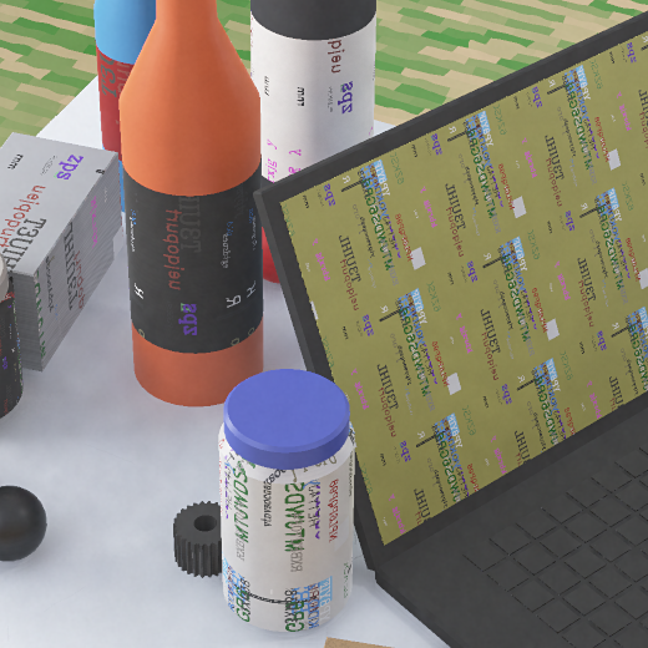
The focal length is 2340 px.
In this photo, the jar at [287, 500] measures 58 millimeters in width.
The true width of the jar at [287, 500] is 58 millimeters.
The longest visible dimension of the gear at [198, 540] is 33 millimeters.
